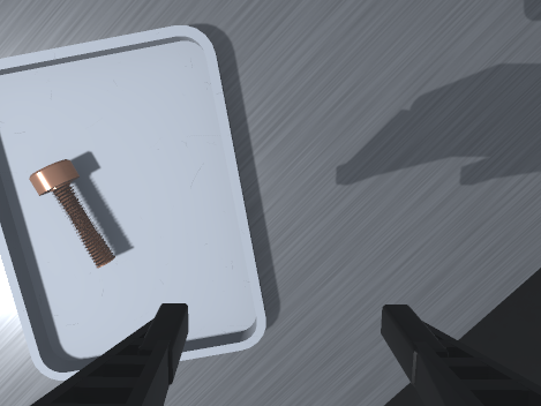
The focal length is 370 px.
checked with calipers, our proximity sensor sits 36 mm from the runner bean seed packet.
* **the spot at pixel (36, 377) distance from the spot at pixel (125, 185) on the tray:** 143 mm
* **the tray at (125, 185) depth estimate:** 214 mm
